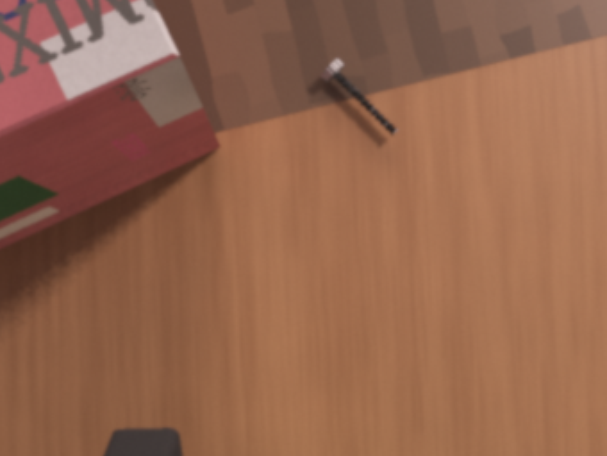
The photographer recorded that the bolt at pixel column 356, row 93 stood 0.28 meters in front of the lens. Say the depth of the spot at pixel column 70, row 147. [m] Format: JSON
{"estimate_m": 0.205}

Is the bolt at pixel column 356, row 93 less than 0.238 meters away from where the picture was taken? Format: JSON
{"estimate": false}

